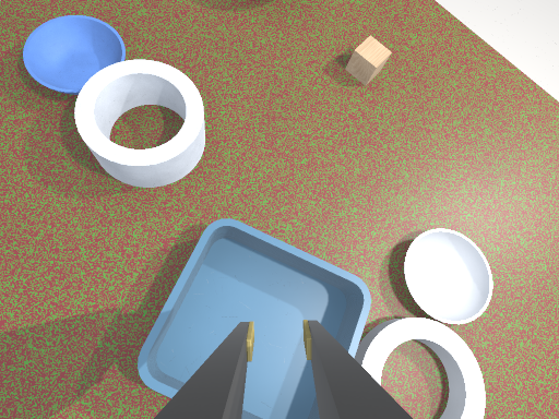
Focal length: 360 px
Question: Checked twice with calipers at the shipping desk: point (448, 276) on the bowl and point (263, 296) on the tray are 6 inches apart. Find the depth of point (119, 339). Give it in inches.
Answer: 9.7 inches.

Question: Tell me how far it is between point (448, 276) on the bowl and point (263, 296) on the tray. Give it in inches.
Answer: 6 inches.

